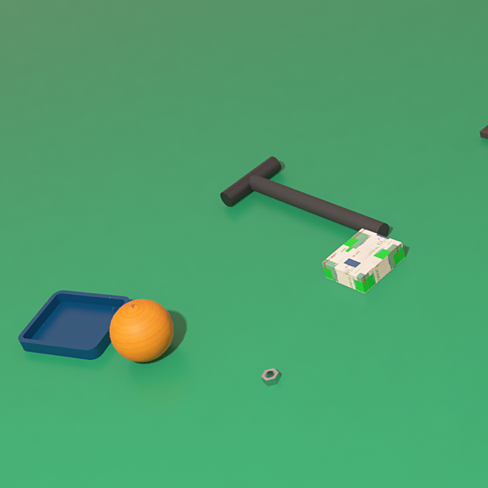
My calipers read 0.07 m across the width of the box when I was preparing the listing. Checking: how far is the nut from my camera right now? About 1.02 m
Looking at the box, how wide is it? 0.07 m
